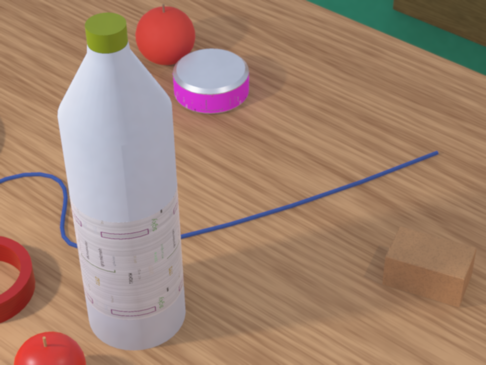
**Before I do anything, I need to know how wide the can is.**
Just about 0.083 m.

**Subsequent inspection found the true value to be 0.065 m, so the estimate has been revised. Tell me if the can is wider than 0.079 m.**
Nope.

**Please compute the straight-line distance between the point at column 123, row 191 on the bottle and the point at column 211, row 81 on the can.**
It comes to 0.303 m.

